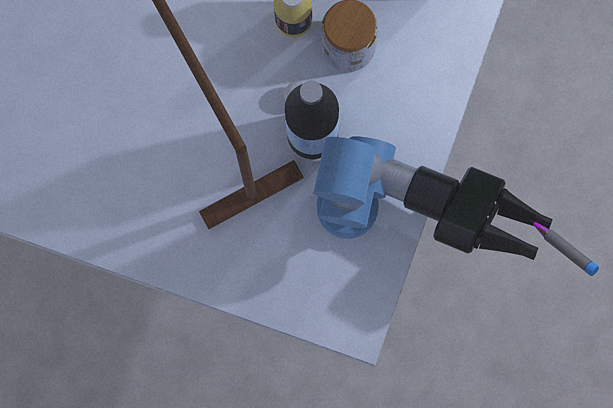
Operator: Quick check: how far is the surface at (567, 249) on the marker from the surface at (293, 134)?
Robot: 1.4 ft
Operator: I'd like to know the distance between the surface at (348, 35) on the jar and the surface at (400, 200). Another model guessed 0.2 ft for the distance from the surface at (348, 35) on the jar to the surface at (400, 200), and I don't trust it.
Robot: 0.8 ft
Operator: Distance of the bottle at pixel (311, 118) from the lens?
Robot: 9 ft
